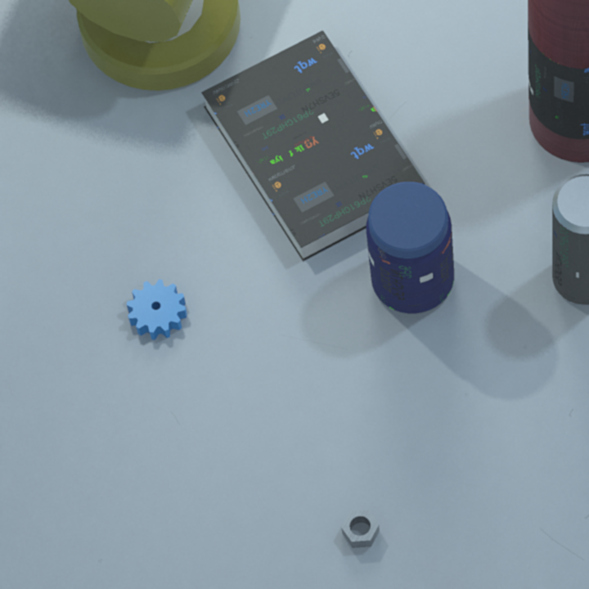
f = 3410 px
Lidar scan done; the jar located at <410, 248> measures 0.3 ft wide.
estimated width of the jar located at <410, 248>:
0.3 ft.
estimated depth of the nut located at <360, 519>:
12.1 ft.
